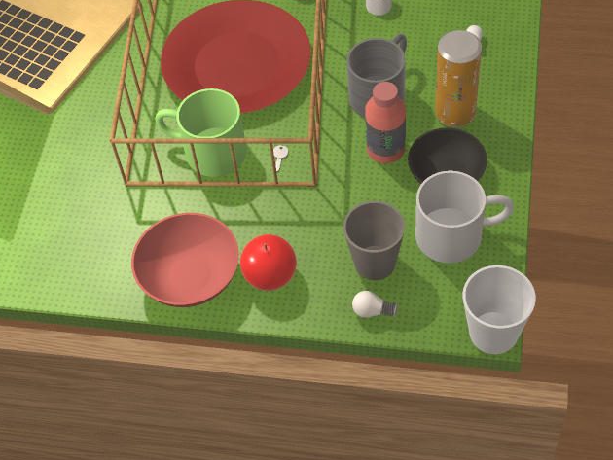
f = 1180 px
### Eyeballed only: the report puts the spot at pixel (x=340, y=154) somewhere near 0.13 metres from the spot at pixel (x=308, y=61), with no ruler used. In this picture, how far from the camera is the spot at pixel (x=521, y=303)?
About 1.34 metres.

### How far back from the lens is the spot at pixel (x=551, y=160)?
About 2.65 metres.

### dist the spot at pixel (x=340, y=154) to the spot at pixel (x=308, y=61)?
About 0.15 metres.

